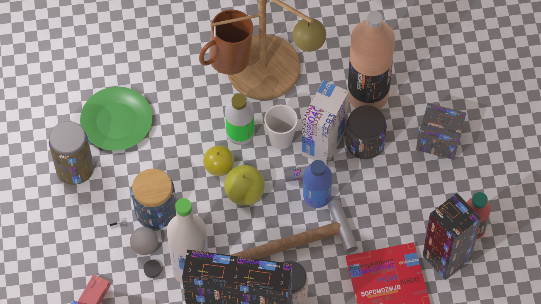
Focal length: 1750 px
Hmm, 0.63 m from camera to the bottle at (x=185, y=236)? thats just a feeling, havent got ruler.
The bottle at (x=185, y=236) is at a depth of 3.31 m.
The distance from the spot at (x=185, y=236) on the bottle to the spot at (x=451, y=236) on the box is 0.5 m.
